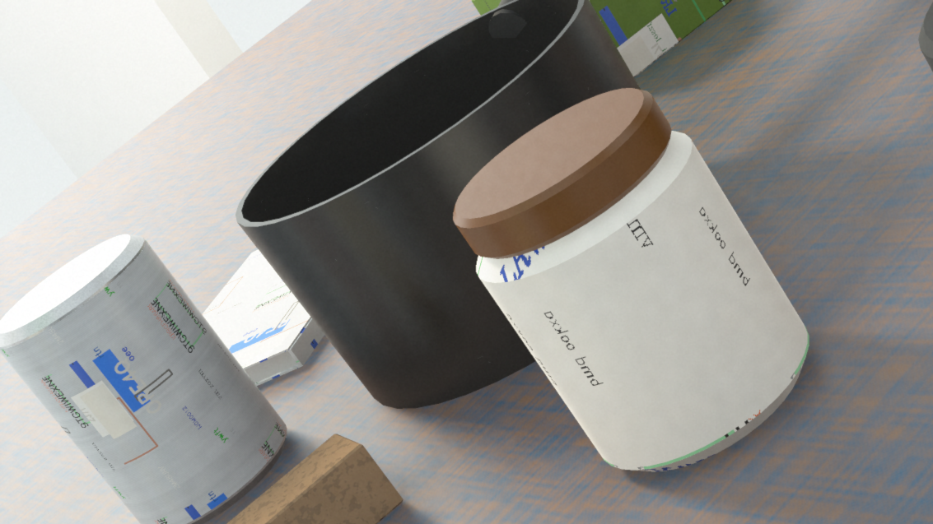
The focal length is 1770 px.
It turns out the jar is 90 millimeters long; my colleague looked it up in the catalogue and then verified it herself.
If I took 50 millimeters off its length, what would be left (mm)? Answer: 40 millimeters
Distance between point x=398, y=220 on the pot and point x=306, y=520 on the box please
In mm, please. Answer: approx. 89 millimeters
